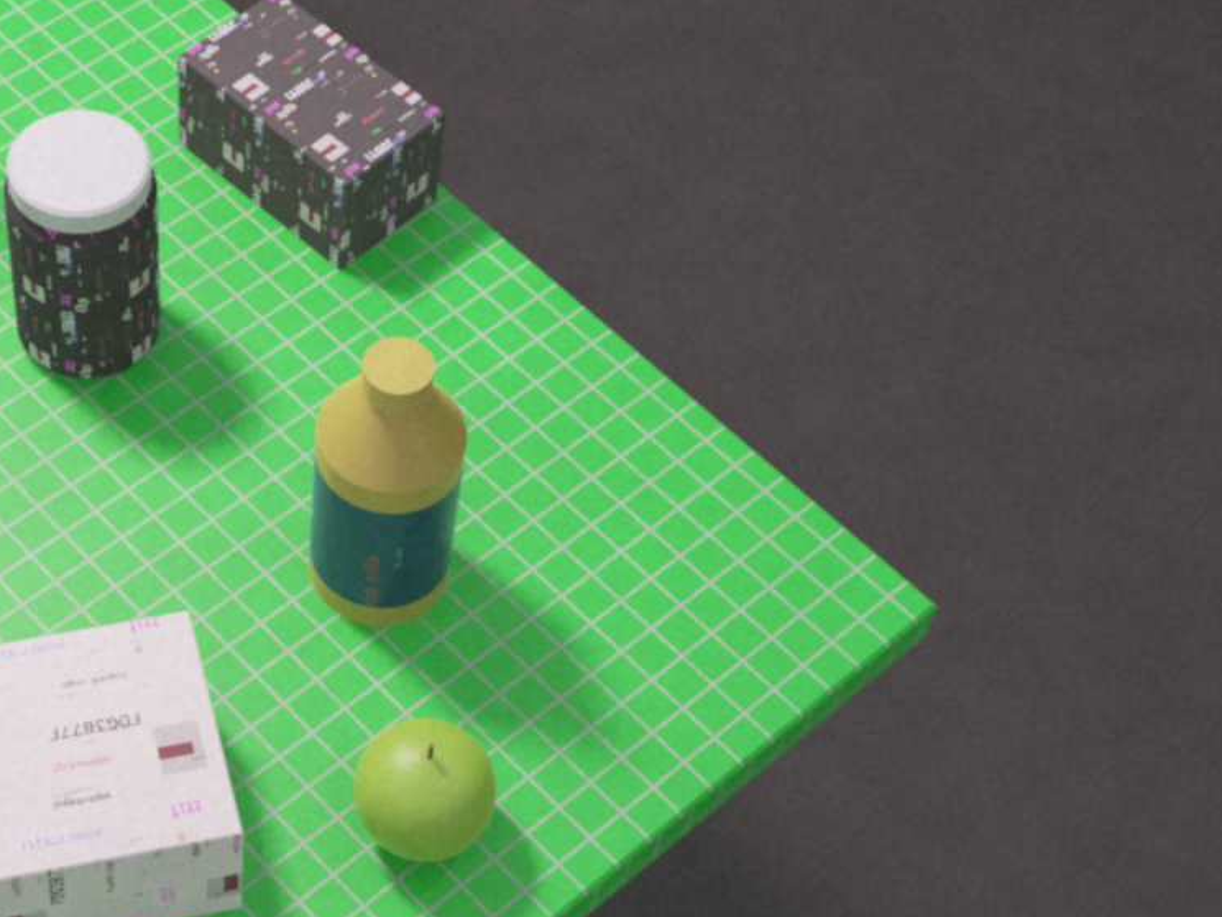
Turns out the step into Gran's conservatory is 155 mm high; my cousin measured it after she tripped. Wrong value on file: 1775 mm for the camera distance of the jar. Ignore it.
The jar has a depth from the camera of 1145 mm.
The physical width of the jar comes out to 69 mm.
